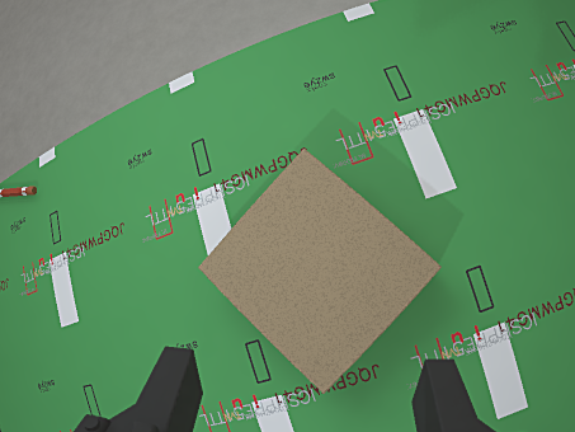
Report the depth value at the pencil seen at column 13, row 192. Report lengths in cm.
42 cm

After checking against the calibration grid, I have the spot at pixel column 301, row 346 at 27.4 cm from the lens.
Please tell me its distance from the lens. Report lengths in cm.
27.4 cm

